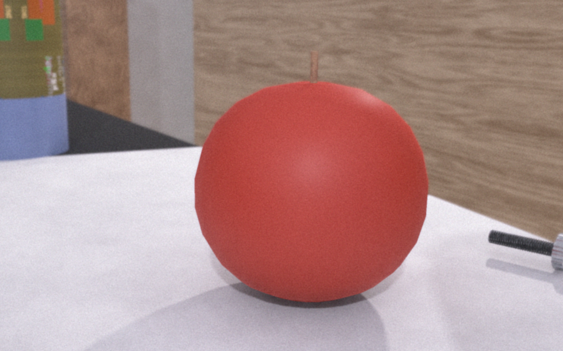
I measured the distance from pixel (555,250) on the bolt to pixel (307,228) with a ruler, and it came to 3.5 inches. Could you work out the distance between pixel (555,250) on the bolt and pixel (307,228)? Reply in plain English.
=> A string stretched from pixel (555,250) on the bolt to pixel (307,228) would measure 3.5 inches.
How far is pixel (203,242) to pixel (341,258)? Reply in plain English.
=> Straight-line distance, pixel (203,242) to pixel (341,258): 3.1 inches.
